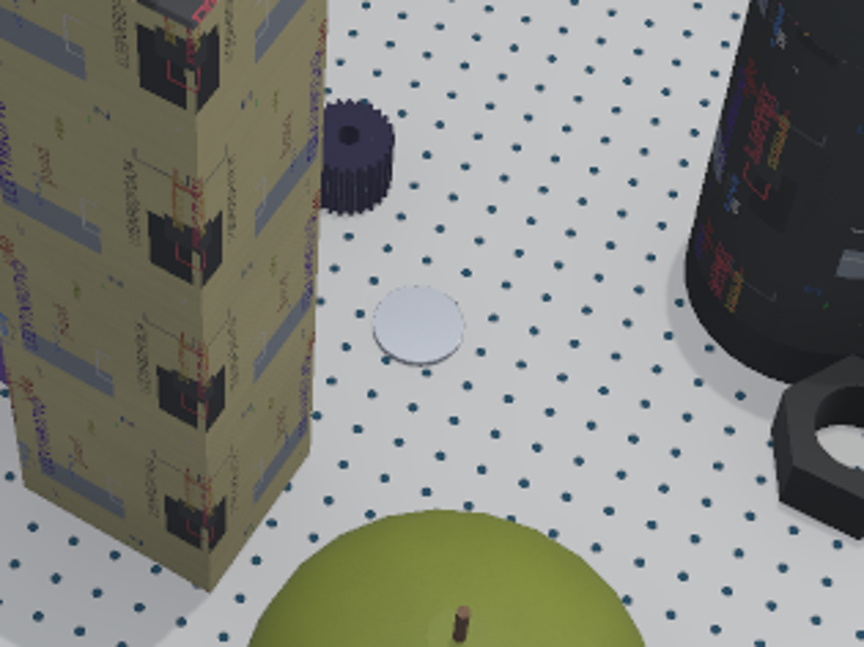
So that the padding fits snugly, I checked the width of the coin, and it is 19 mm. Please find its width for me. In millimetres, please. 19 mm
